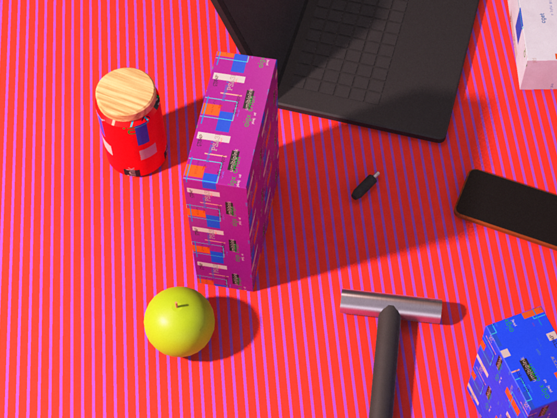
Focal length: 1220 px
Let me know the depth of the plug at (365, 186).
142.4 centimeters
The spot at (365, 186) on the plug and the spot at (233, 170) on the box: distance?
27.4 centimeters
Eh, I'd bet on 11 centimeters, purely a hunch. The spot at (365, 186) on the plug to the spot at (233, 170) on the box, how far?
27.4 centimeters
